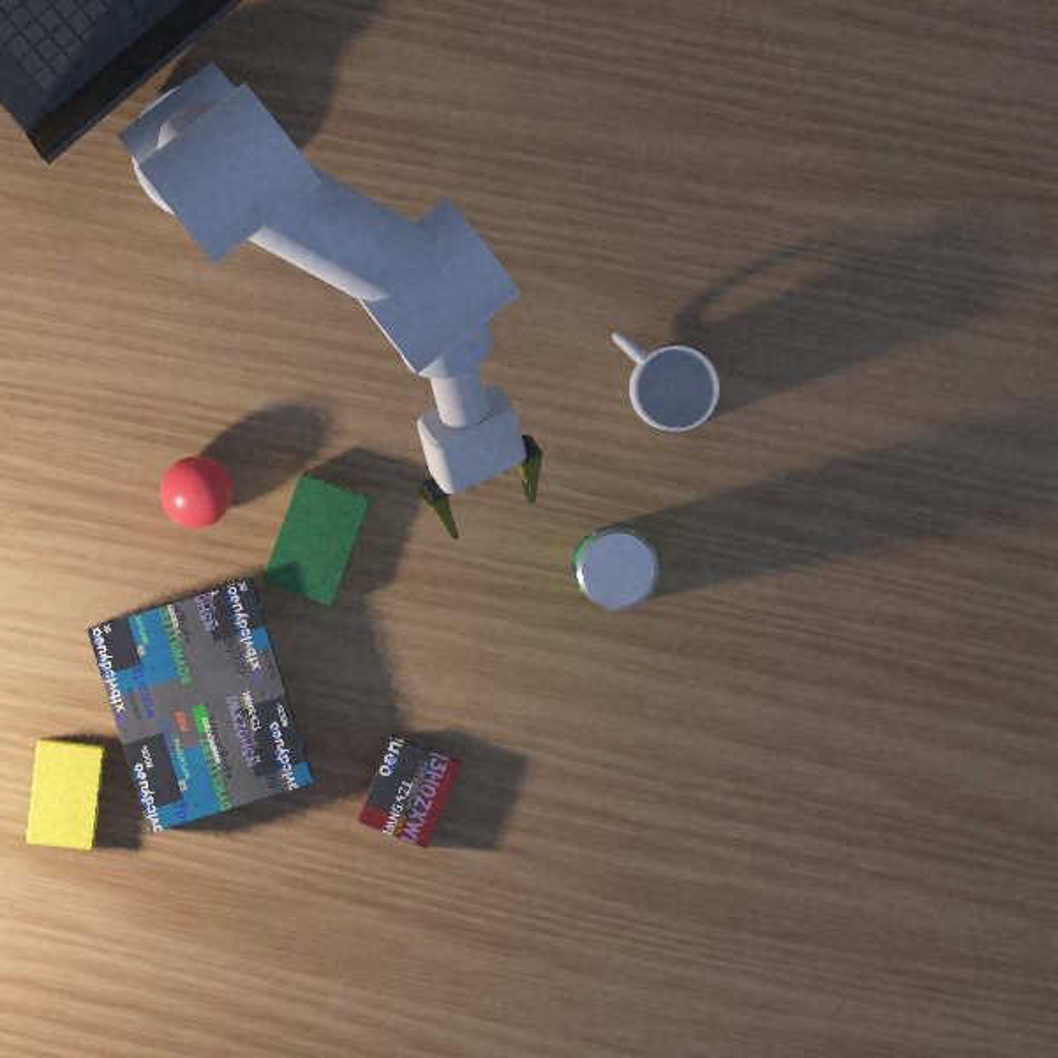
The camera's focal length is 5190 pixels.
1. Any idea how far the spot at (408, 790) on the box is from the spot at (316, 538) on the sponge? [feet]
0.8 feet
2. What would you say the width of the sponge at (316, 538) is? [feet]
0.2 feet
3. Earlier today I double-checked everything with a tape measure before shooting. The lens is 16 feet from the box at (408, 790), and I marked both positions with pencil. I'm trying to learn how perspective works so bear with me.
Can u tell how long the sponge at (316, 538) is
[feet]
0.4 feet
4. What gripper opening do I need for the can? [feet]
0.3 feet
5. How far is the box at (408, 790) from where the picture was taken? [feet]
16 feet
